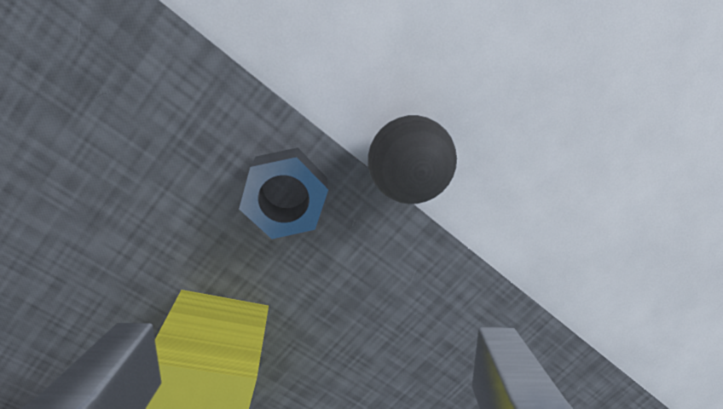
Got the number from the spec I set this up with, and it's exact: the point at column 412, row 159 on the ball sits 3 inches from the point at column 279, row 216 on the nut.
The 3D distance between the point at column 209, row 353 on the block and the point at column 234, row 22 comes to 6 inches.
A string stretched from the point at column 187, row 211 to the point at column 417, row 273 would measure 5 inches.
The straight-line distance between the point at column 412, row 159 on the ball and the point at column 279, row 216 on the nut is 3 inches.
